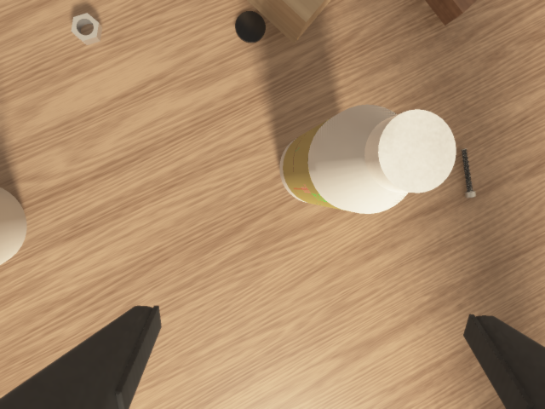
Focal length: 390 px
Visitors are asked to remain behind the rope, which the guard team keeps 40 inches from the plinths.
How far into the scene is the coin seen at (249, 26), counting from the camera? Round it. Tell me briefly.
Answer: The coin seen at (249, 26) sits about 11 inches away.
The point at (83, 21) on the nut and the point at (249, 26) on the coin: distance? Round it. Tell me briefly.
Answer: They're about 4 inches apart.
